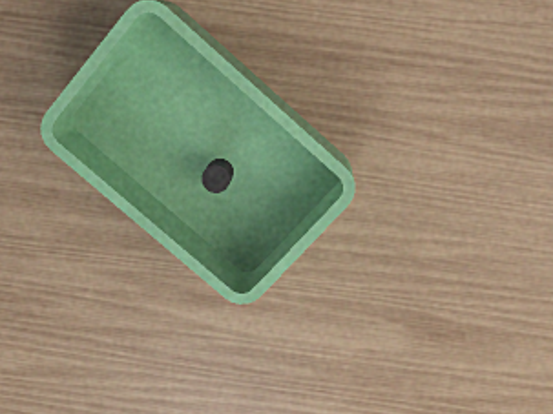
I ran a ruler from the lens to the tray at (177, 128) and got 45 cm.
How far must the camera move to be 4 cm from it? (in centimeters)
41 cm

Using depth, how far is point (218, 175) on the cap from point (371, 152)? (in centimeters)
9 cm

